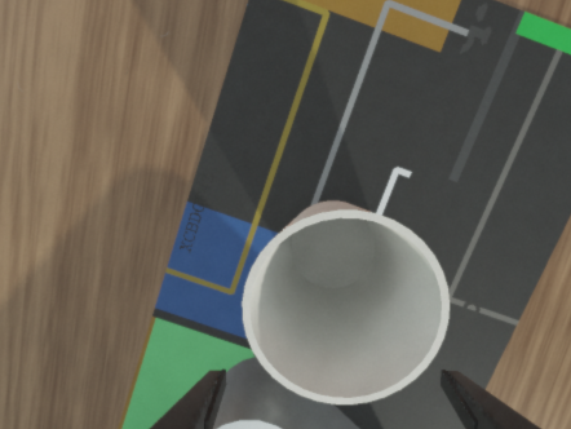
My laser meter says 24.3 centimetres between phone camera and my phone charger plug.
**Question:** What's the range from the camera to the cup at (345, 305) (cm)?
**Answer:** 25.1 centimetres.

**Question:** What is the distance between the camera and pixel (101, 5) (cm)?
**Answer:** 25.7 centimetres.

